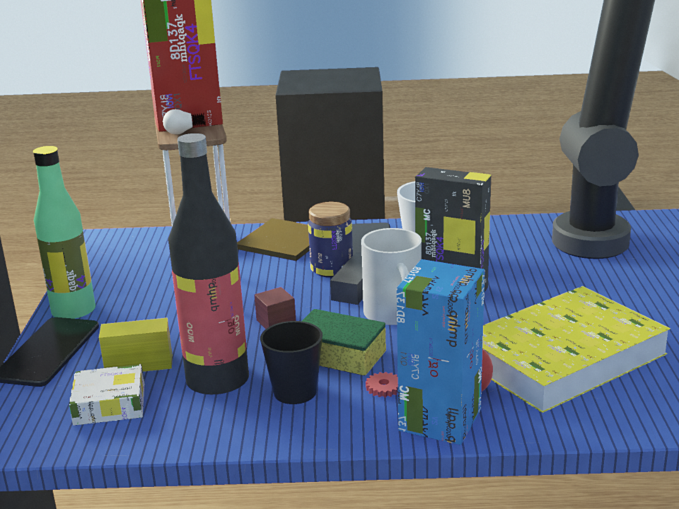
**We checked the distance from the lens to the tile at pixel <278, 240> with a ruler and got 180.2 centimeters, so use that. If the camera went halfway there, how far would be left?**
90.1 centimeters.

